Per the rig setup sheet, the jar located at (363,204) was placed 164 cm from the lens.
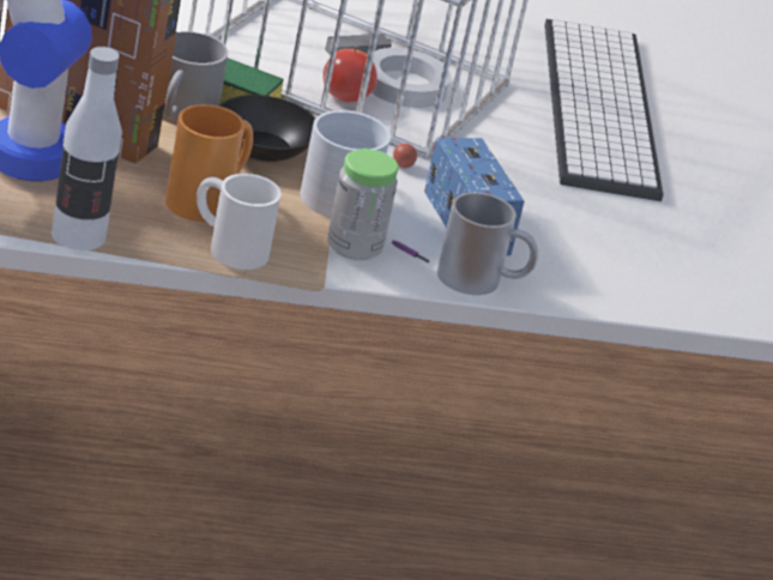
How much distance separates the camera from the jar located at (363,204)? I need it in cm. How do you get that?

Distance from the camera ≈ 164.0 cm (your figure)
Answer: 164.0 cm
